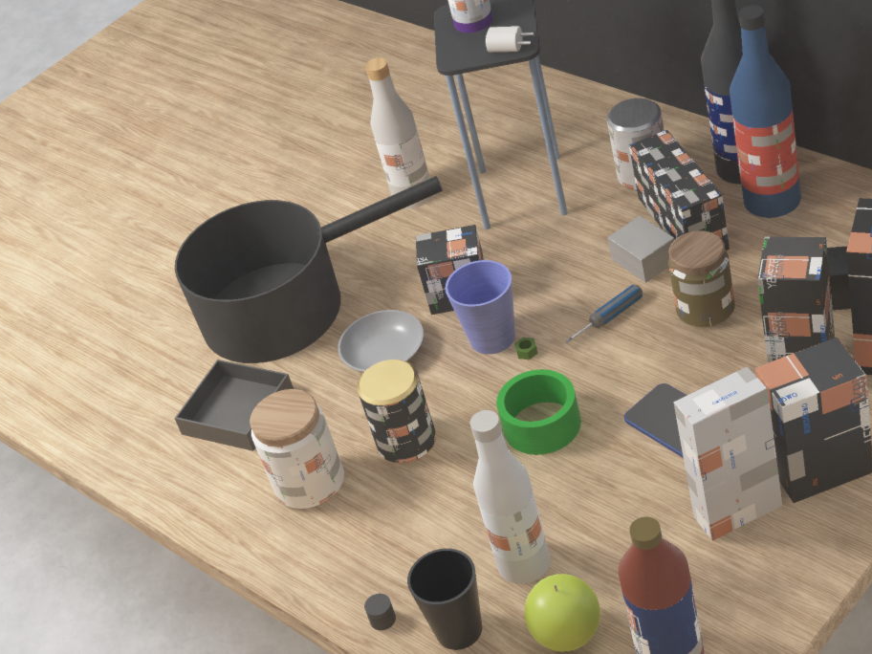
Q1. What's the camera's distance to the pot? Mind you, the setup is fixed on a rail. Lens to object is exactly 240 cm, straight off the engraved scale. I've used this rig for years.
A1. 240 cm

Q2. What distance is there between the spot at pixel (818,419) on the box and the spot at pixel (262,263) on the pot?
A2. 88 cm

